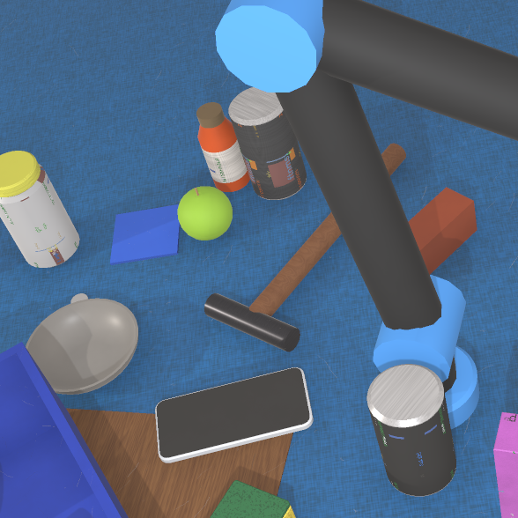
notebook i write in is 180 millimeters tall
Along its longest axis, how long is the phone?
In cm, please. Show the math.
Distance from the camera ~ 106.1 cm
Opposite edges: (157, 433), (308, 396)
Size in the image = sqrt((308 - 157)**2 + (433 - 396)**2) = 155 px
Focal length ~ 1060 px
True size = distance from the camera * size in the image / focal length = 106.1 * 155 / 1060 = 15.5 cm
